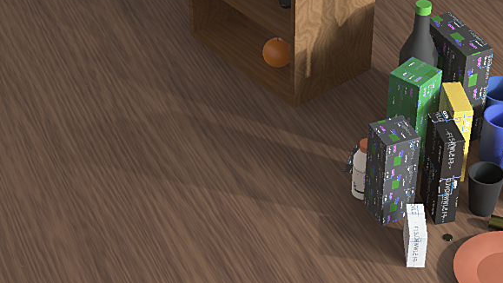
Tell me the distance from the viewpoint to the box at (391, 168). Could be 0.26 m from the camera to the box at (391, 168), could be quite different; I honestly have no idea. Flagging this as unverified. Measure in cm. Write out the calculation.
True size ≈ 20.5 cm
Endpoints: (388, 222), (395, 116)
Apparent size = sqrt((395 - 388)^2 + (222 - 116)^2) = 106 px
Focal length ≈ 1110 px
Distance = focal length * true size / apparent size = 1110 * 20.5 / 106 = 214.7 cm
